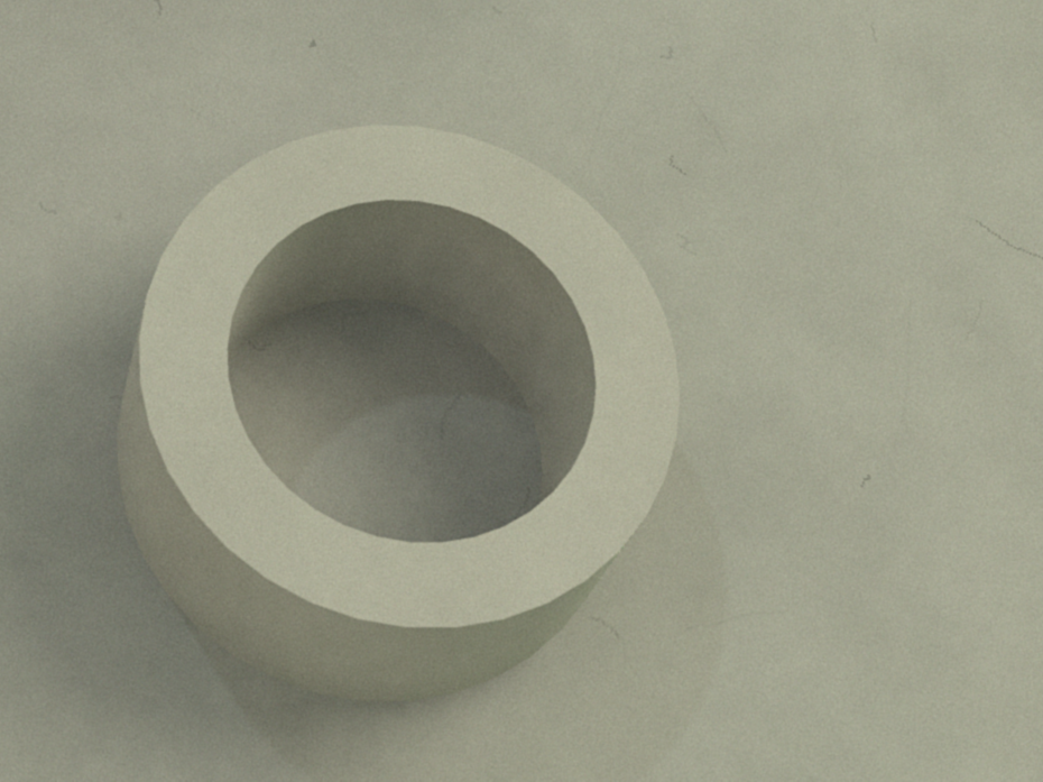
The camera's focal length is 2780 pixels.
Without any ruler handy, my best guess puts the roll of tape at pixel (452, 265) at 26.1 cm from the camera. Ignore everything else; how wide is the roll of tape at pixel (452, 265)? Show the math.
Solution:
Distance ≈ 55.9 cm
Endpoints: (166, 249), (605, 571)
Apparent size = √((605 − 166)² + (571 − 249)²) = 544 px
True size = distance × apparent size ÷ focal length = 55.9 × 544 ÷ 2780 = 10.9 cm
